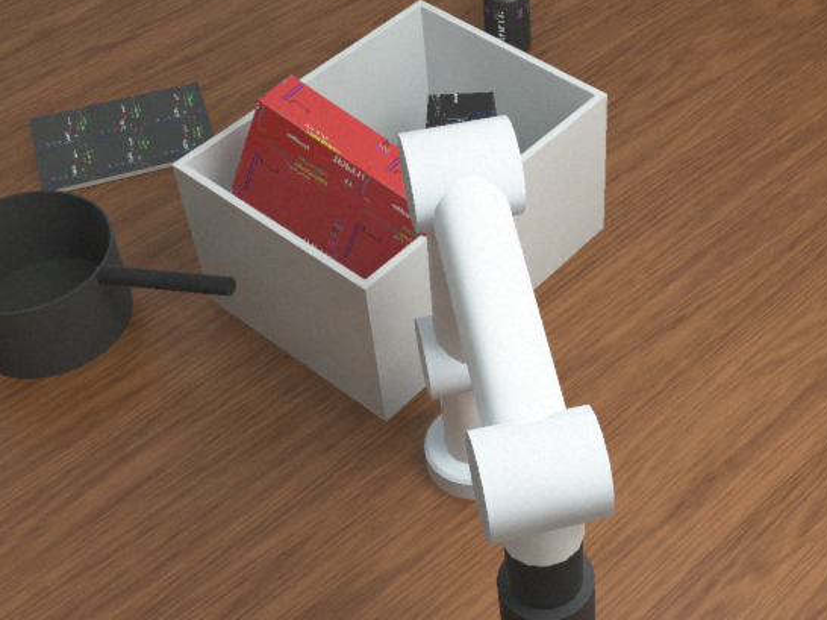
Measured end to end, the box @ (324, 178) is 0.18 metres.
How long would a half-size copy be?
0.09 metres
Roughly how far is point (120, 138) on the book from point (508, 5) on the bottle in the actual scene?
0.47 metres
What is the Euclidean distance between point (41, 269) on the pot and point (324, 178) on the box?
0.4 metres
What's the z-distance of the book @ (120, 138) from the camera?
1.55 metres
